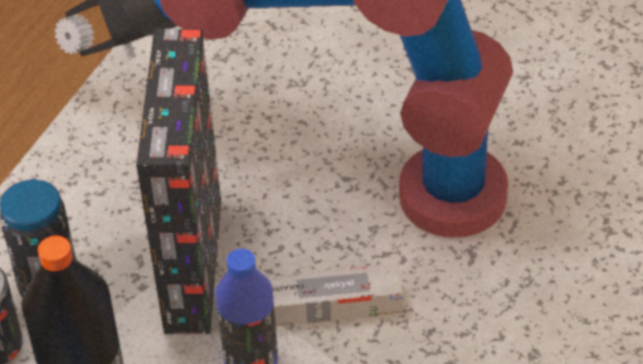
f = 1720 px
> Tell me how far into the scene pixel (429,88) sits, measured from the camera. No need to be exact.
1.9 m
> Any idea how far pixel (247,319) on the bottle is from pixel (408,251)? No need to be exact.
0.3 m
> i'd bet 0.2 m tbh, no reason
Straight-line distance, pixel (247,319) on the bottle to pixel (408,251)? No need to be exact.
0.3 m
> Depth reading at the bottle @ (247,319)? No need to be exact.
1.8 m
